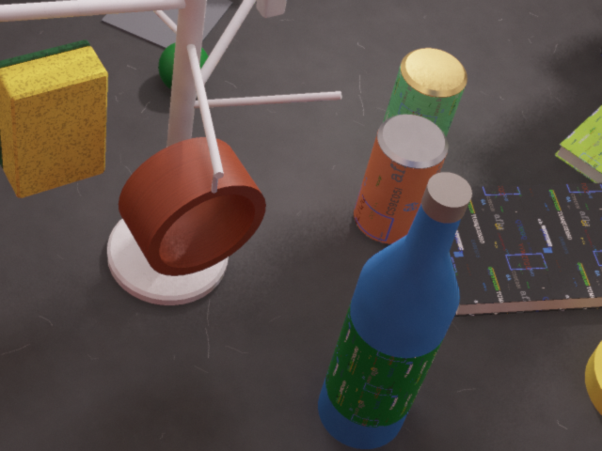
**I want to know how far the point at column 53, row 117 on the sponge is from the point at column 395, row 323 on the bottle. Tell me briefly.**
Estimated: 28 cm.

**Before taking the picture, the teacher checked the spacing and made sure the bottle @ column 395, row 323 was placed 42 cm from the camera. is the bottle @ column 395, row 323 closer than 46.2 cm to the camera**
yep

